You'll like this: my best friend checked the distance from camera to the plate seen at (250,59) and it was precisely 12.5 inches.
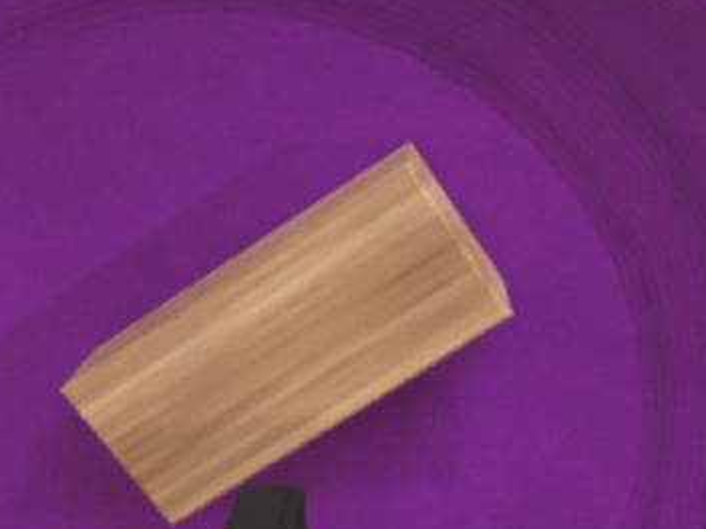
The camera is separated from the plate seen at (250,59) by 12.5 inches.
